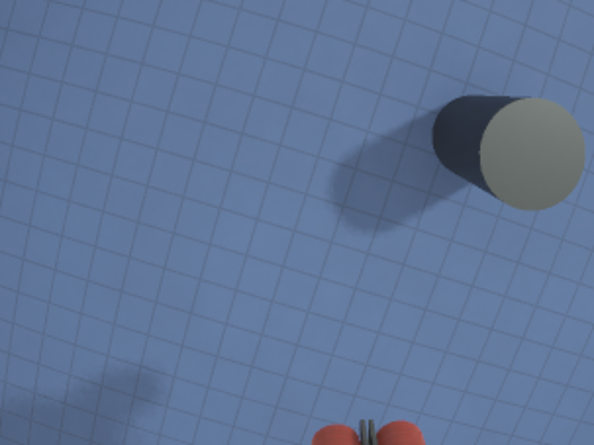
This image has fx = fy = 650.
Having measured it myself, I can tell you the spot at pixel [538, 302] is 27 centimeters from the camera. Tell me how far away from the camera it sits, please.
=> The stated value is 27 centimeters.
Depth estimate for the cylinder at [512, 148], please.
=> 18.2 centimeters.
